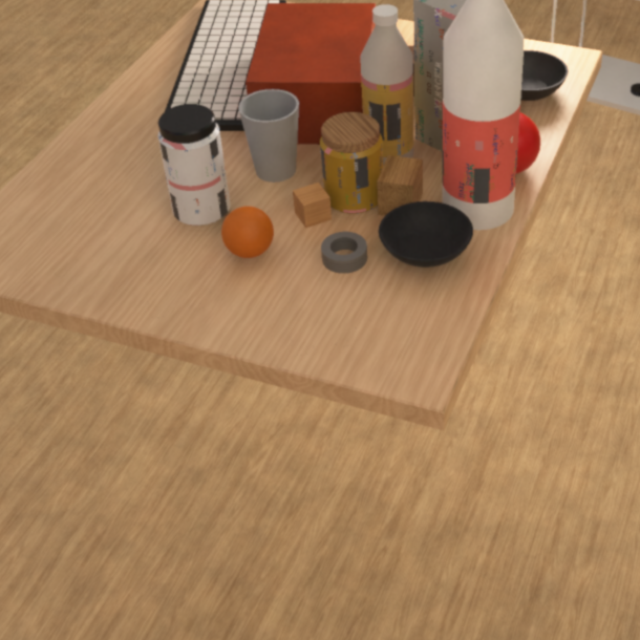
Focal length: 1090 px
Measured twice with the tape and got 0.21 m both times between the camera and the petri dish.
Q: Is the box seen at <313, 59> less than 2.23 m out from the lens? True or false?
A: true
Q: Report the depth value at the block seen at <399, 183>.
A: 1.29 m
